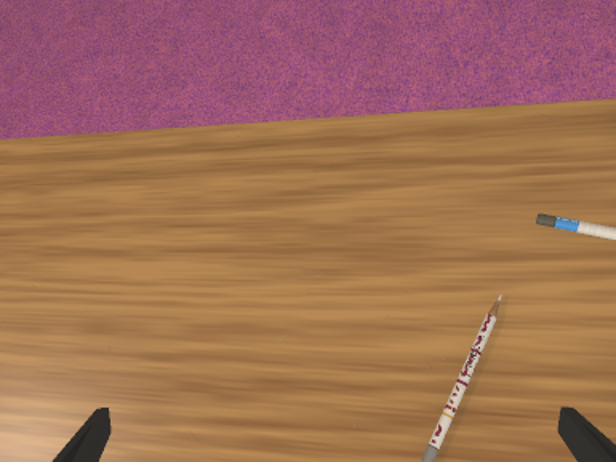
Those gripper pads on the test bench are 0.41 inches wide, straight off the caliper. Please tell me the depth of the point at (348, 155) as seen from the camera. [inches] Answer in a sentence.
The point at (348, 155) sits 19.8 inches from the camera.
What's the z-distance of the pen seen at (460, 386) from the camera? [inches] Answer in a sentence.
Seen from the camera, the pen seen at (460, 386) lies at a depth of 16 inches.
